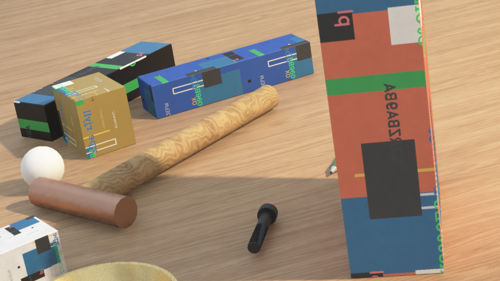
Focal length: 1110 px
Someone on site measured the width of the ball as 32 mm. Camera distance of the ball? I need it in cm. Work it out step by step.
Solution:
Real span ≈ 3.2 cm (your figure)
Edge pixels: (20, 167), (62, 161)
Apparent span = √((62 - 20)² + (167 - 161)²) = 42 px
Distance from the camera = focal length × real span / apparent span = 1110 × 3.2 / 42 = 84.6 cm
